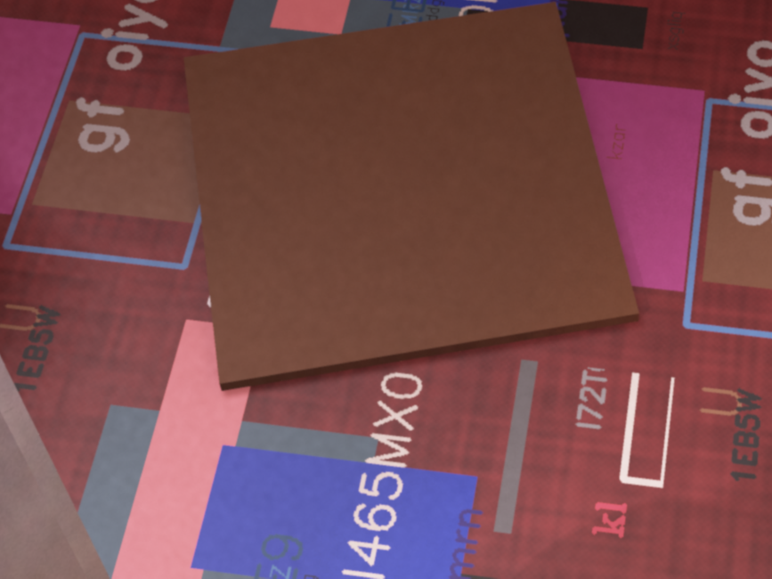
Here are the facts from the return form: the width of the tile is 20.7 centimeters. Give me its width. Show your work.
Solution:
Physical span = 20.7 cm (your figure)
No estimate is needed, so the answer is 20.7 cm.
